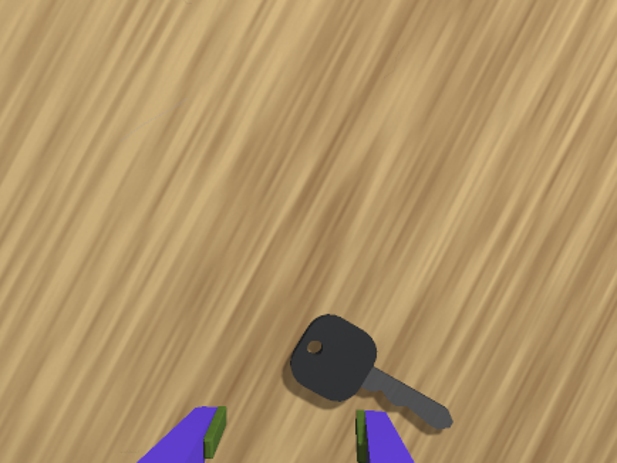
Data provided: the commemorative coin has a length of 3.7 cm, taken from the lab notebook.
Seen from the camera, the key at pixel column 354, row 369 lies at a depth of 14.6 cm.
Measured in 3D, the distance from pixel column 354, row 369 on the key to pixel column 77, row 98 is 9.4 cm.
